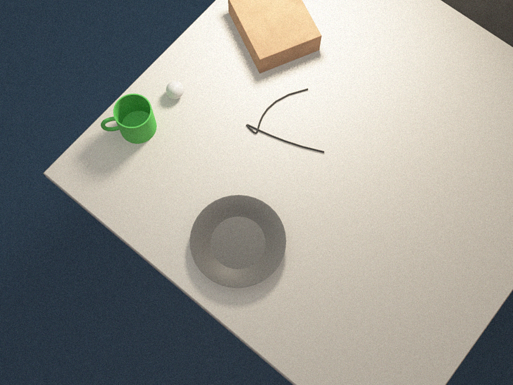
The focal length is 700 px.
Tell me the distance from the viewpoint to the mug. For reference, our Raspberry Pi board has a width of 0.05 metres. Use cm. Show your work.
Physical size ~ 10.7 cm
Opposite edges: (113, 108), (156, 128)
Size in pixels = sqrt((156 - 113)**2 + (128 - 108)**2) = 47 px
Distance = focal length * physical size / size in pixels = 700 * 10.7 / 47 = 159.4 cm
